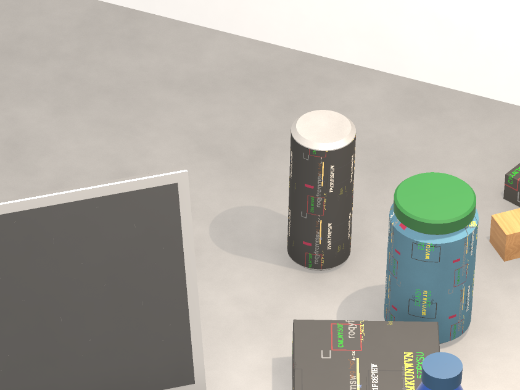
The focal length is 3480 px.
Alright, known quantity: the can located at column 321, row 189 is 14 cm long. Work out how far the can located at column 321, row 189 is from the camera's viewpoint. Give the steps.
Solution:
True size = 14.0 cm (as stated)
Edges: (318, 270), (324, 110)
Size in pixels = √((324 - 318)² + (270 - 110)²) = 160 px
Depth = focal length · true size / size in pixels = 3480 · 14.0 / 160 = 304.5 cm
